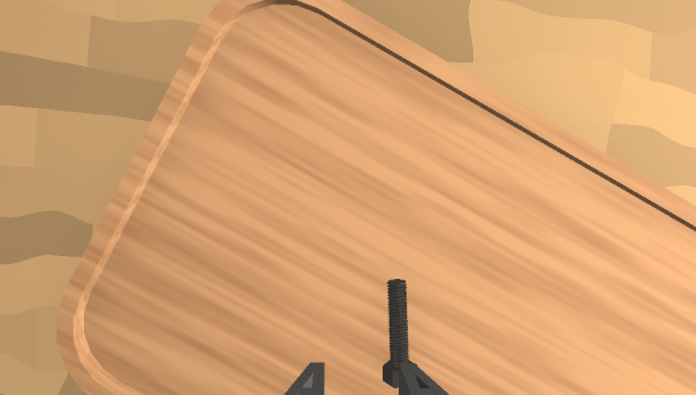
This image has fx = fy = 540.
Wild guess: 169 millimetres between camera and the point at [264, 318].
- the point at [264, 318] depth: 229 millimetres.
